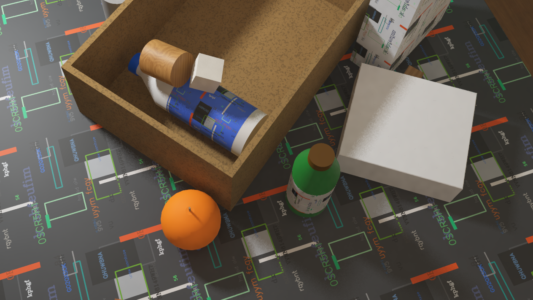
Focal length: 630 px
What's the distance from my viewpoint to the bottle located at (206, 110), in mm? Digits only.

824

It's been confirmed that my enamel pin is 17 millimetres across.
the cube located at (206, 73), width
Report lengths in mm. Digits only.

38

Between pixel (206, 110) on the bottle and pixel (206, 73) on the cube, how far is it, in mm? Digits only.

59

